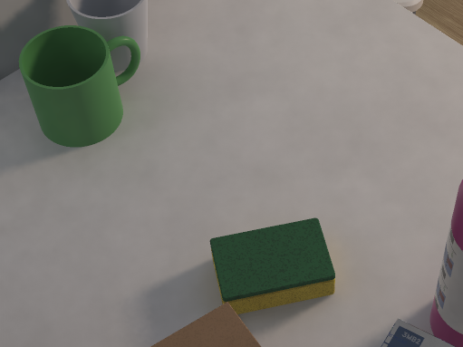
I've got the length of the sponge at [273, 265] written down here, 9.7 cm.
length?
9.7 cm.
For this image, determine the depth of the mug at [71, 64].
91.8 cm.
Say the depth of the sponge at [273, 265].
77.9 cm.
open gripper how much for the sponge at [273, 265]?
6.9 cm.
